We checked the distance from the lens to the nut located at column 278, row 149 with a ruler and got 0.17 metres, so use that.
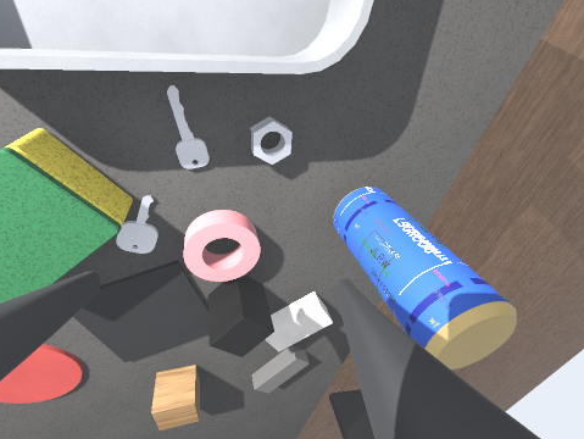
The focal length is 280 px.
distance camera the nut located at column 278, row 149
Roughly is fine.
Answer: 0.17 metres
